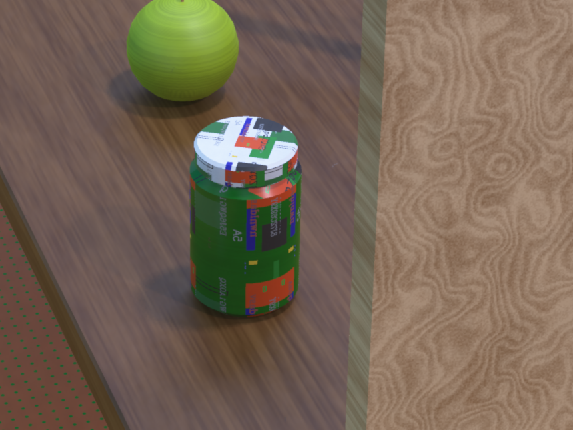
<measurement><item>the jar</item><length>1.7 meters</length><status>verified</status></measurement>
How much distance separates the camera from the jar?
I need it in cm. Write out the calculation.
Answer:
1.7 meters can't be right, so I'll go by the picture.
Real size ≈ 12.2 cm
Opposite edges: (245, 117), (245, 316)
Size in the image = 316 - 117 = 199 px
Focal length ≈ 2180 px
Distance from the camera = focal length · real size / size in the image = 2180 · 12.2 / 199 = 133.6 cm
